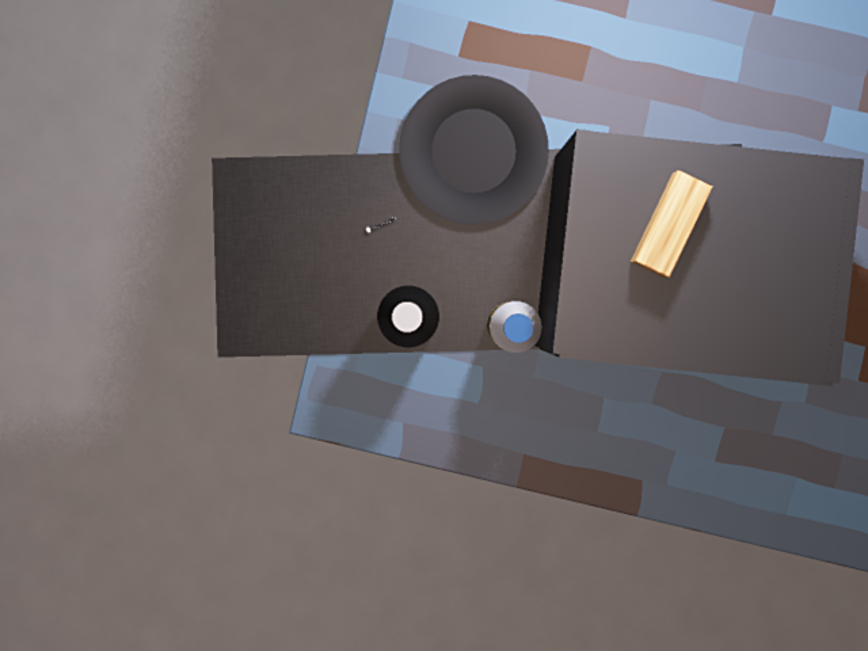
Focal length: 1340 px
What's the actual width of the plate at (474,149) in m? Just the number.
0.17
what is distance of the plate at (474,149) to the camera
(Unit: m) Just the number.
1.53
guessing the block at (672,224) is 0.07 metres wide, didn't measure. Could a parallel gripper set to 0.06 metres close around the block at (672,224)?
yes
